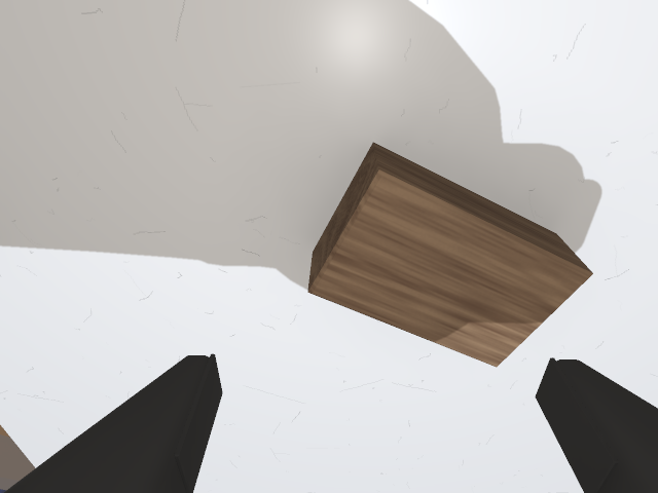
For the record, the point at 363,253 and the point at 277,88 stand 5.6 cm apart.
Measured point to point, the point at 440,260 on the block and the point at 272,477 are 18.5 cm apart.
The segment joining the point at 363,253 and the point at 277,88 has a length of 5.6 cm.
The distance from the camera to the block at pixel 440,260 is 12 cm.
